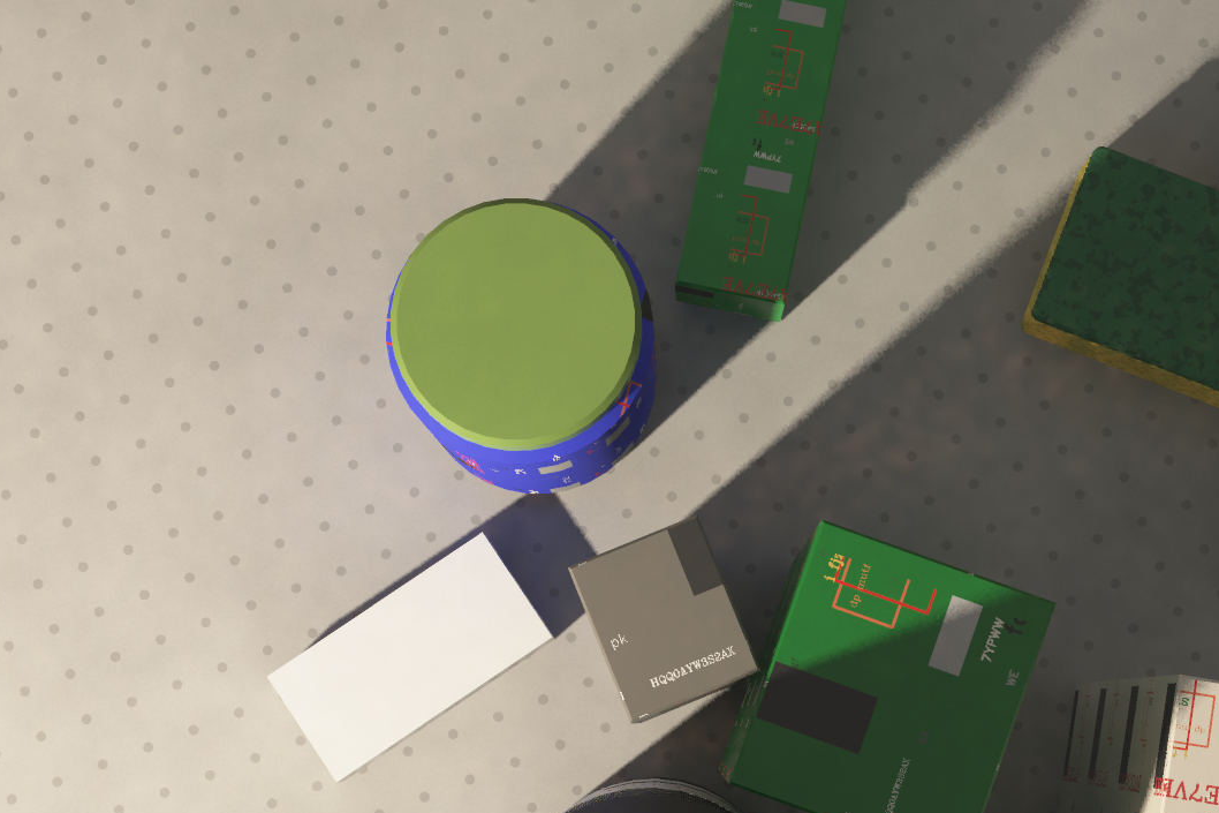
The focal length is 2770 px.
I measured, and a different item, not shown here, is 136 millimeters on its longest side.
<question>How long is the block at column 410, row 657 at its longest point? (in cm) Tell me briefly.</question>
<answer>Roughly 8.6 cm at its longest.</answer>
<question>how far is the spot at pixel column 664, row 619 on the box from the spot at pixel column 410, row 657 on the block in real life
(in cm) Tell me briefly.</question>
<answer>My estimate is 19.6 cm.</answer>
